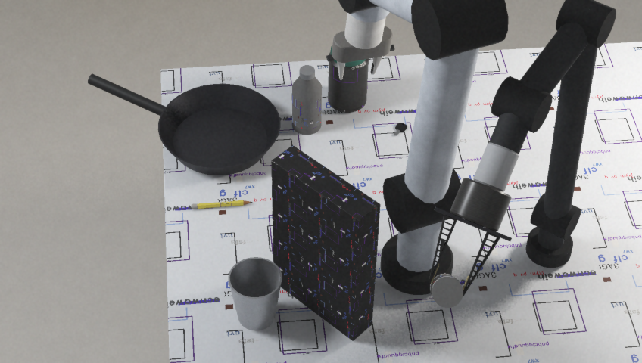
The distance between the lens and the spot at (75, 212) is 3.59m.
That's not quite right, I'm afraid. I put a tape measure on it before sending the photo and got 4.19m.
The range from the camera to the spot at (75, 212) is 4.19m.
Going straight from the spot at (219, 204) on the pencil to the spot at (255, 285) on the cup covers 0.28m.
